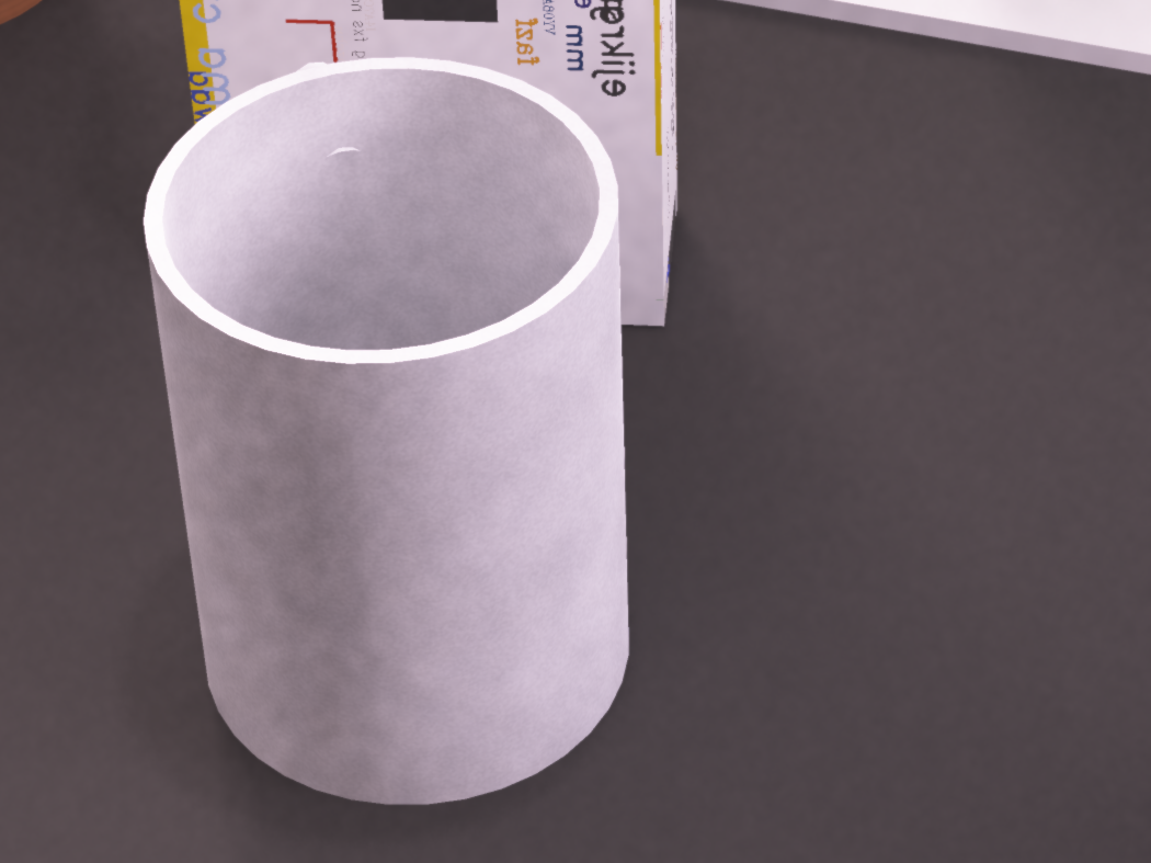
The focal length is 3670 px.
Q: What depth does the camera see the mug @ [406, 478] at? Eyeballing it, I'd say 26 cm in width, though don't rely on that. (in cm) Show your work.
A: True span ≈ 7.6 cm
Endpoints: (174, 436), (622, 425)
Span in pixels = √((622 - 174)² + (436 - 425)²) = 448 px
Distance = focal length × true span / span in pixels = 3670 × 7.6 / 448 = 62.3 cm
